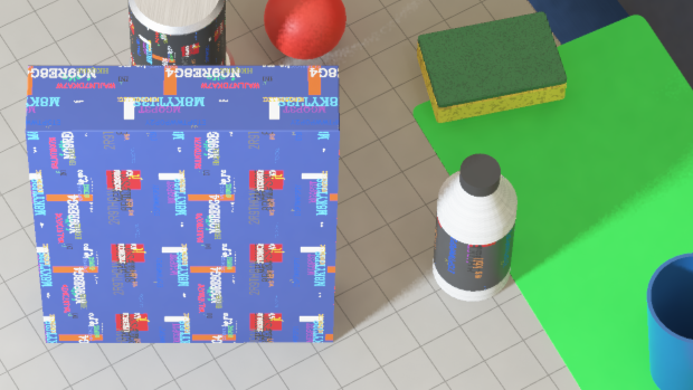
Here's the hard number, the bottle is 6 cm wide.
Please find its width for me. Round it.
6 cm

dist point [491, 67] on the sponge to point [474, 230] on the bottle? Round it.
22 cm

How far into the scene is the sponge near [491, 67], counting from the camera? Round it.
302 cm

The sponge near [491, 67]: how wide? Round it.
8 cm

